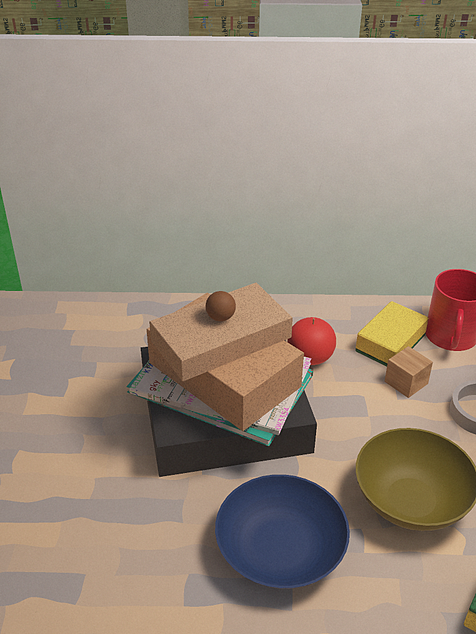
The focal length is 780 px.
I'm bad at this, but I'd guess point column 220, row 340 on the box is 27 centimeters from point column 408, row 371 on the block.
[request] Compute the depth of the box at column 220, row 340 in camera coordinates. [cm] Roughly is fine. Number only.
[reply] 100
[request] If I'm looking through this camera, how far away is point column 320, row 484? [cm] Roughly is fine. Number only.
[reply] 105
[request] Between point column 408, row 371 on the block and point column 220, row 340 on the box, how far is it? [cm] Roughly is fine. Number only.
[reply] 32
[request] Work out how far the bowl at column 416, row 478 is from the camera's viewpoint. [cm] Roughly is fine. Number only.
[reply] 105
